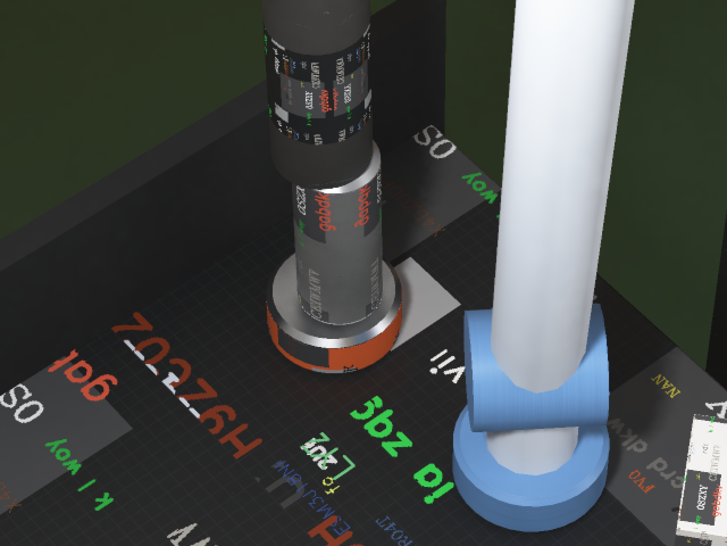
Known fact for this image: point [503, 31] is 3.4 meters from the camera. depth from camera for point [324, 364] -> Depth: 2.05 meters.
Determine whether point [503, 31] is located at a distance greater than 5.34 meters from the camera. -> no
